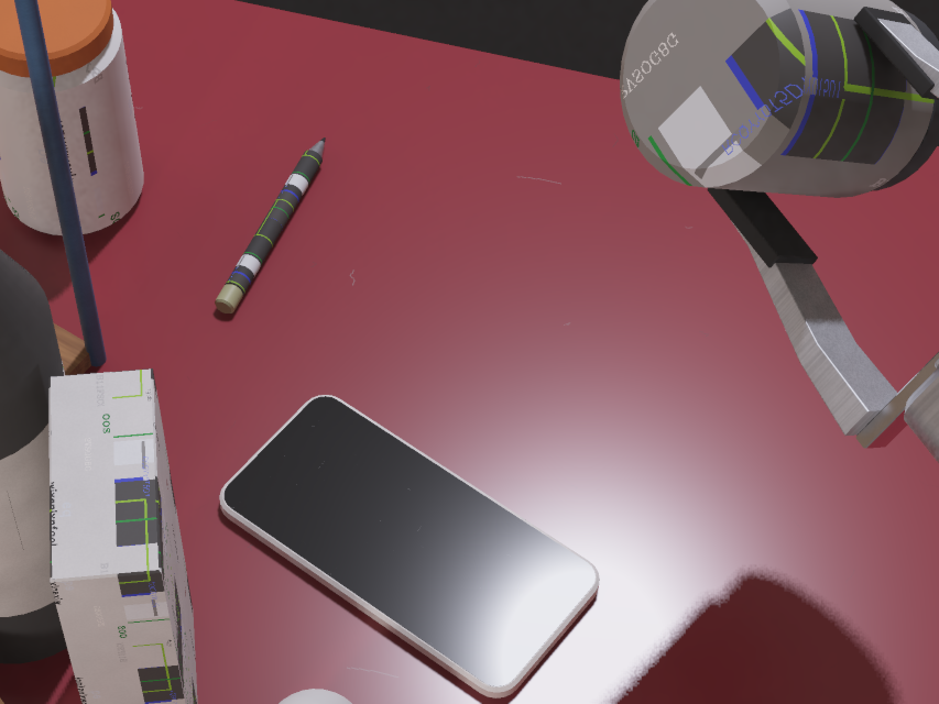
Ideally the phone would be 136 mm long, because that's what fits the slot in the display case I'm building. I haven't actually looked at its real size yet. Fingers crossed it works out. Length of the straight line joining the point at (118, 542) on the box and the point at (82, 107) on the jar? 300 mm
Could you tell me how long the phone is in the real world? 161 mm
